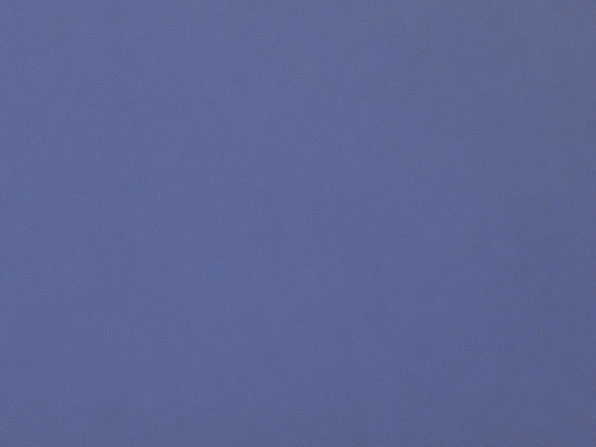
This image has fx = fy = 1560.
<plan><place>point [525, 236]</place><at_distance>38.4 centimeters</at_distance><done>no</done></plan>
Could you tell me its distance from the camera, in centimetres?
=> 43 centimetres
